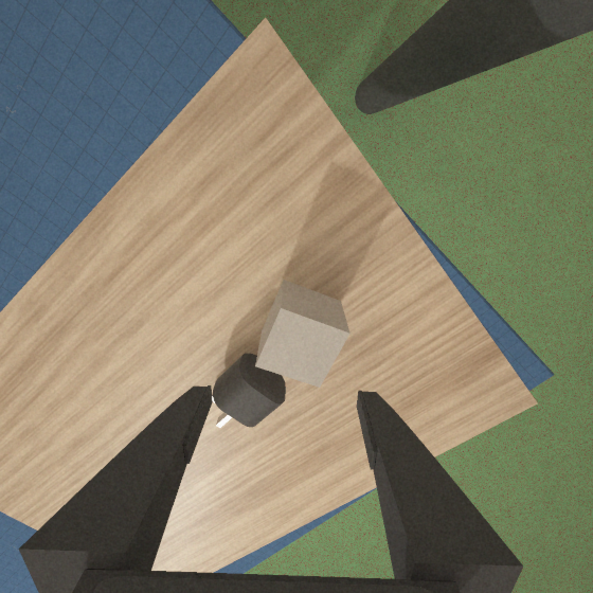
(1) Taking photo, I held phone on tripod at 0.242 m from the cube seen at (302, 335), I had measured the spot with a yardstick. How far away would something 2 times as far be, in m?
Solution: 0.484 m.
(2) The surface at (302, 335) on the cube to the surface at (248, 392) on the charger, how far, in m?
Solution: 0.079 m.
